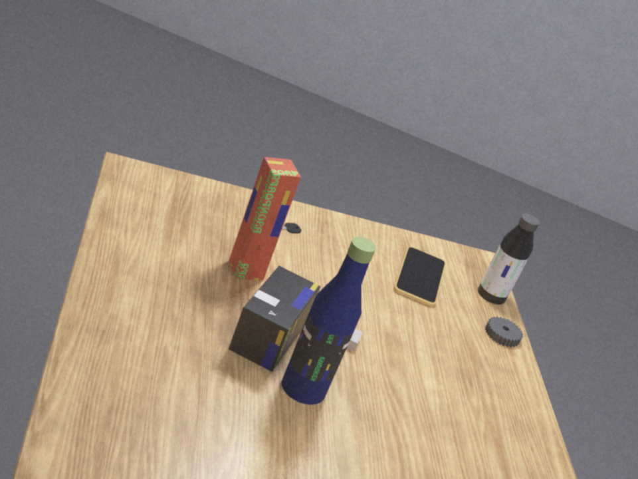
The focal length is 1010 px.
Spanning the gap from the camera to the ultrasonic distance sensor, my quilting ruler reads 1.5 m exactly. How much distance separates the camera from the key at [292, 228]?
~1.6 m
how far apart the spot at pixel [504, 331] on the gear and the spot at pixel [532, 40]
~2.62 m
